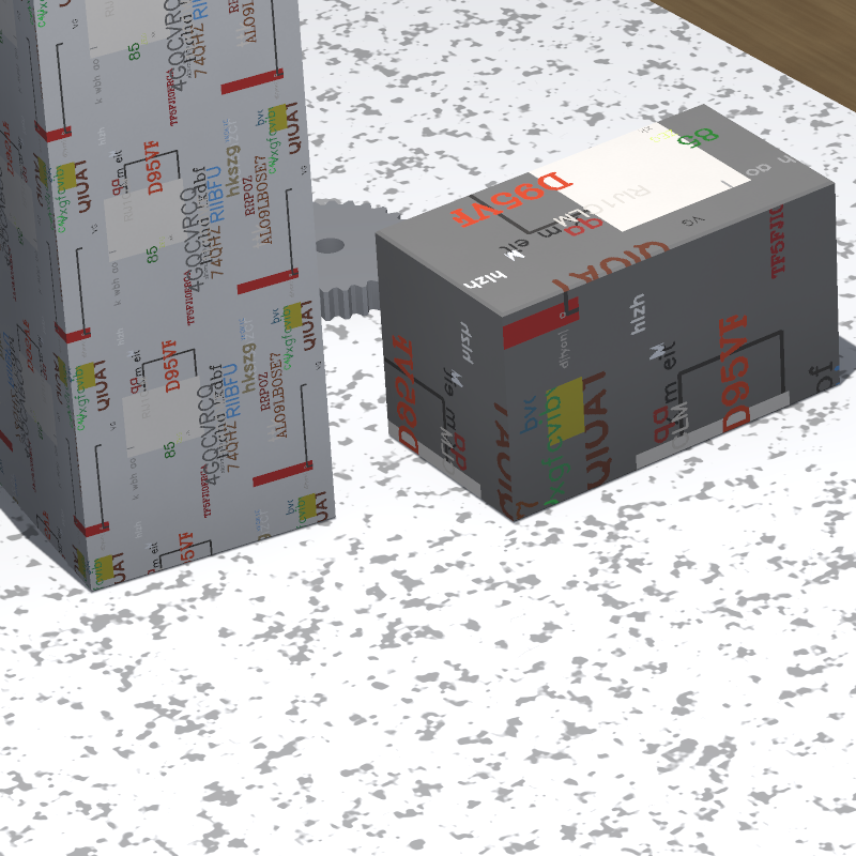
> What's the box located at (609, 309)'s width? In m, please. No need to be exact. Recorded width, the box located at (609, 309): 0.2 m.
Measured across, the box located at (609, 309) comes to 0.2 m.
